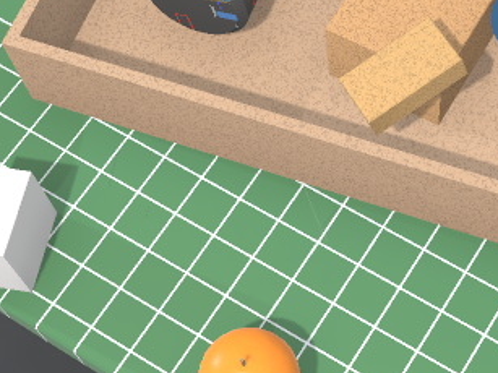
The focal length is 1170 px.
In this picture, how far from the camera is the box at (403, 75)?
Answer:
Close to 0.769 m.
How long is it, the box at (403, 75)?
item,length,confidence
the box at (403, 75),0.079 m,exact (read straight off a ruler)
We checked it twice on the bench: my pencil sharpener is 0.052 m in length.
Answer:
It's 0.079 m long.
